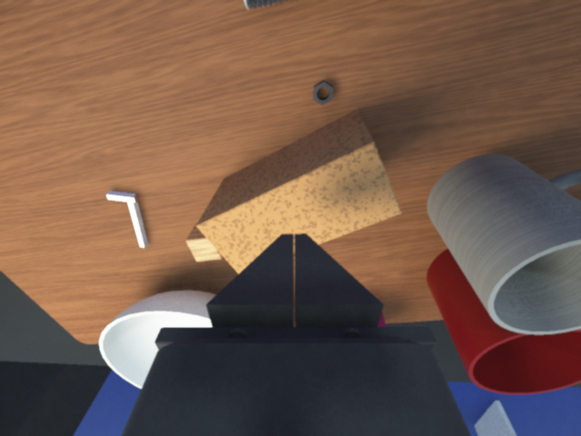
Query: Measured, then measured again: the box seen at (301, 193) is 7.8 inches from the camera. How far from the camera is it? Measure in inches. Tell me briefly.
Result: That's 7.8 inches.
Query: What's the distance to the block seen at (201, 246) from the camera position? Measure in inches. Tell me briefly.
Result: 12.1 inches.
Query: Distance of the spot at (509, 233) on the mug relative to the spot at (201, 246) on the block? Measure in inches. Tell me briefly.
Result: It comes to 10.9 inches.
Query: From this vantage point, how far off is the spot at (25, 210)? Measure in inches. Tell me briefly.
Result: 13.3 inches.
